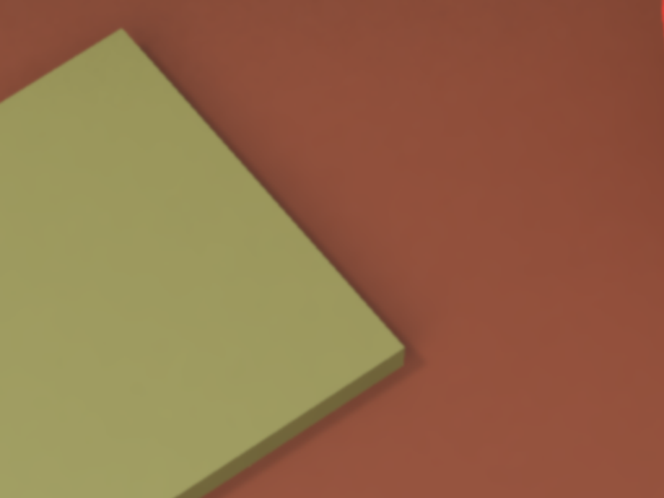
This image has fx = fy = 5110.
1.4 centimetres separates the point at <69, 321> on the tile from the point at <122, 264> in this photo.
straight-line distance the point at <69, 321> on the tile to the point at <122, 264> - 1.4 centimetres
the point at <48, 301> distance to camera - 84.3 centimetres
